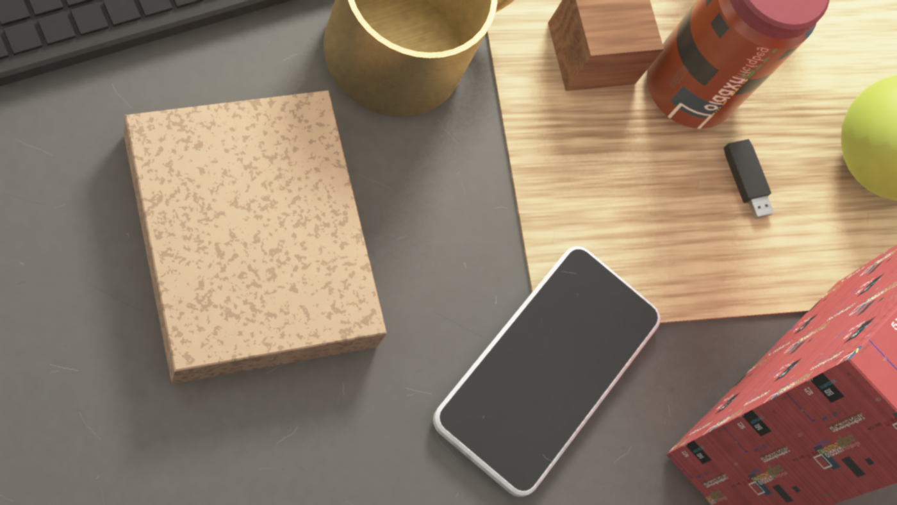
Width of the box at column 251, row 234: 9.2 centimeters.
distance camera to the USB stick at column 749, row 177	67.6 centimeters
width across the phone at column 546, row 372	5.4 centimeters
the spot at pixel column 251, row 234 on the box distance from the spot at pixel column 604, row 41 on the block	18.9 centimeters
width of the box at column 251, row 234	9.2 centimeters
